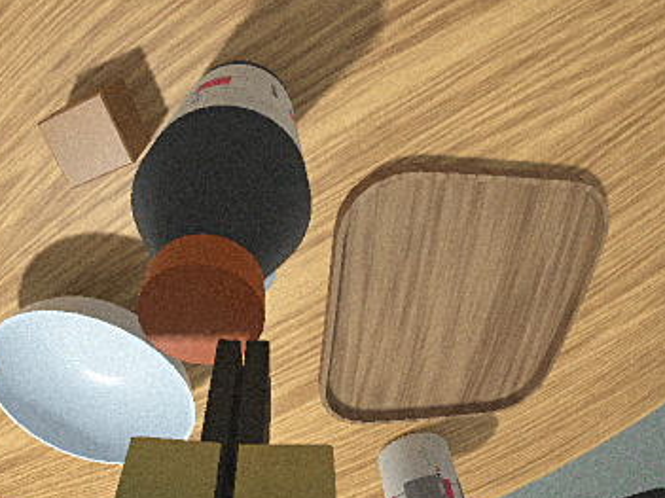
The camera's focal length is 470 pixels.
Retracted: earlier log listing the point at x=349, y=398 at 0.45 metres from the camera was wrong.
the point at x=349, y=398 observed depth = 0.4 metres
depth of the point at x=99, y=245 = 0.3 metres
